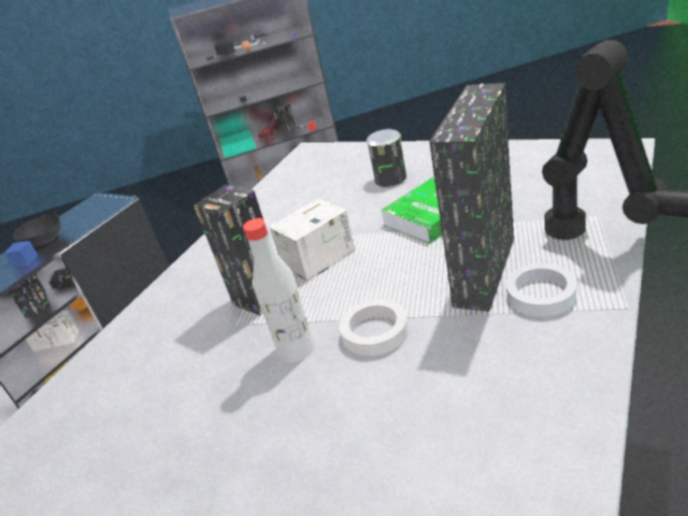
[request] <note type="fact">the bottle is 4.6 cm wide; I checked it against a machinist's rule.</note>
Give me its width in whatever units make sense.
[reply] 4.6 cm
